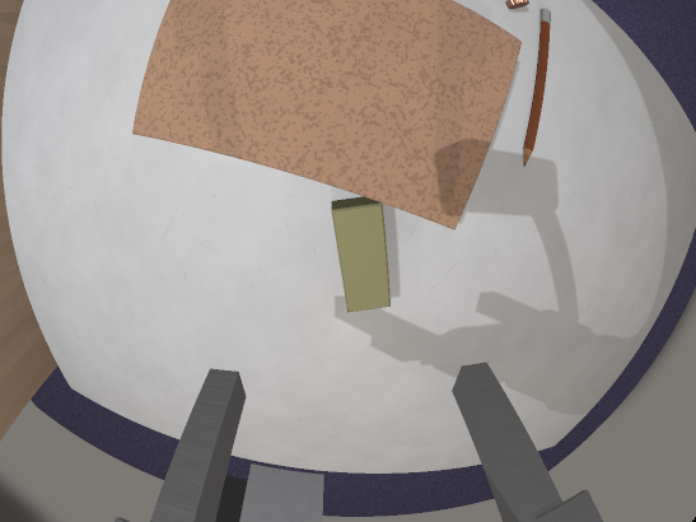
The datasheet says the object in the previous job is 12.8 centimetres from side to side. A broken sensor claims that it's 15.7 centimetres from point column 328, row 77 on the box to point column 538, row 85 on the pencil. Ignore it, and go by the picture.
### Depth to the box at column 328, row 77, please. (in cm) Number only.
12.3

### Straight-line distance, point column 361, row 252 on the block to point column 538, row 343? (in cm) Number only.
25.8

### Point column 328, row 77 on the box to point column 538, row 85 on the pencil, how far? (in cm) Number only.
16.4

